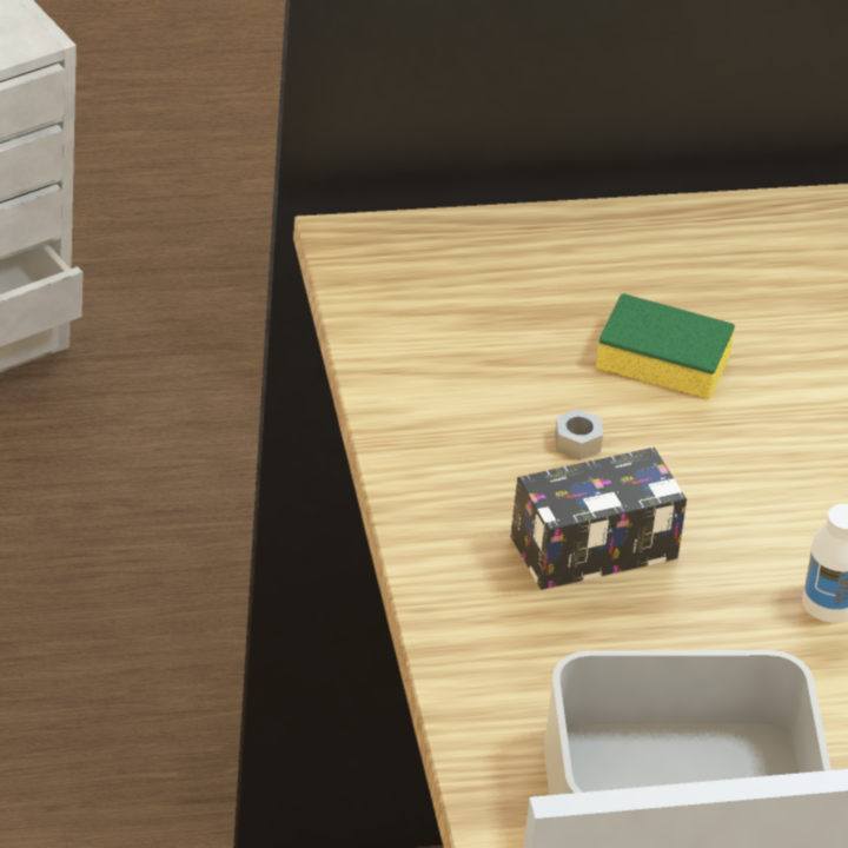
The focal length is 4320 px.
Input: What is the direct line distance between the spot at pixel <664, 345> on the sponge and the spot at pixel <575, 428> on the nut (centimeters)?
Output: 12 cm.
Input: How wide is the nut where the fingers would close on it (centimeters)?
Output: 4 cm.
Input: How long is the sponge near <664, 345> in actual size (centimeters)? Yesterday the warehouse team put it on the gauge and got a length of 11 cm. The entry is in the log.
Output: 11 cm.
